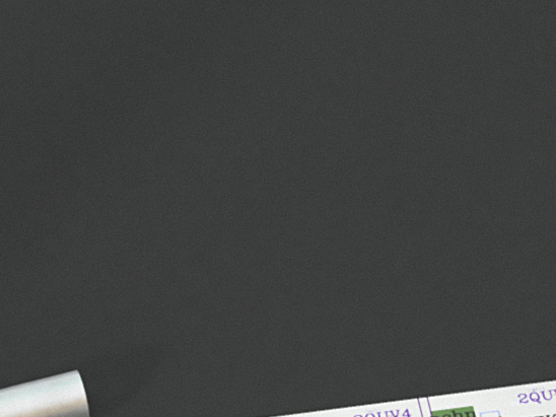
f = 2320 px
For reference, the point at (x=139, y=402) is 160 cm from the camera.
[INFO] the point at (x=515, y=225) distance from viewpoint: 172 cm
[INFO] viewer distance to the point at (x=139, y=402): 160 cm
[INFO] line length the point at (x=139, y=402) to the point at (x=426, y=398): 20 cm
